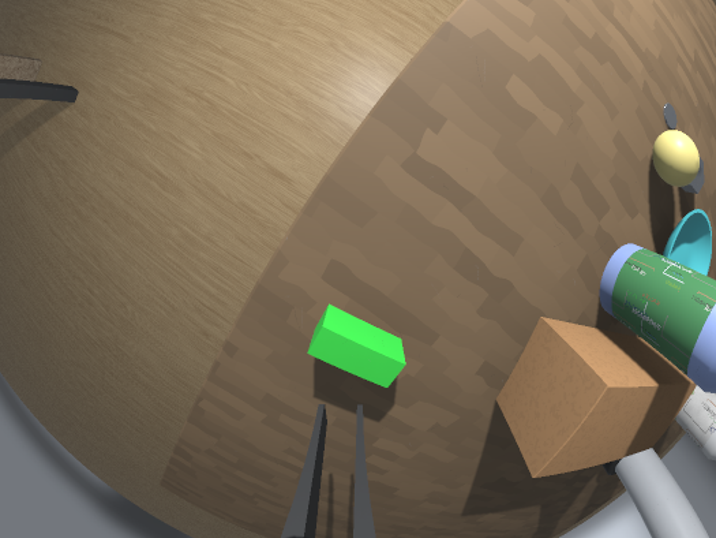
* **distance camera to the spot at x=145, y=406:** 1218 millimeters
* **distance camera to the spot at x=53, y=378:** 1297 millimeters
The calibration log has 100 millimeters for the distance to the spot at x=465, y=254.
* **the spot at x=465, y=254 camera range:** 100 millimeters
